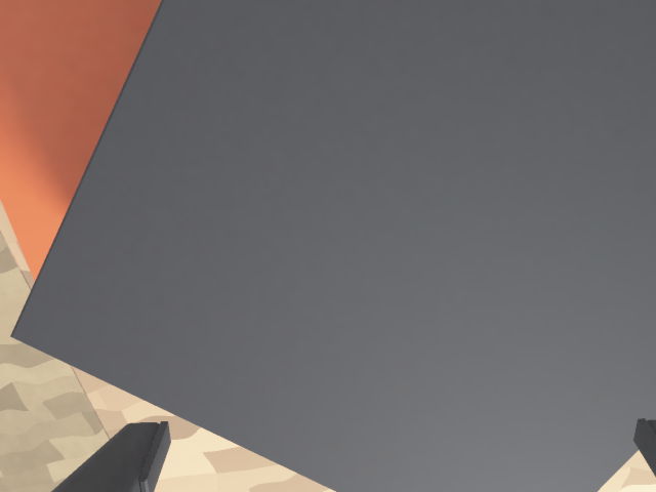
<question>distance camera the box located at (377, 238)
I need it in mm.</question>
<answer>182</answer>
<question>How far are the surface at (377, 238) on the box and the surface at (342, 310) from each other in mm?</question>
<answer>24</answer>
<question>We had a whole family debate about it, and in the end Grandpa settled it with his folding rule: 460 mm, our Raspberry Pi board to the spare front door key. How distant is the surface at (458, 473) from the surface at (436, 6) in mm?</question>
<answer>142</answer>
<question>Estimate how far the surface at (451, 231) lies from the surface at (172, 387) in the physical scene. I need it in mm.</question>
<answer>97</answer>
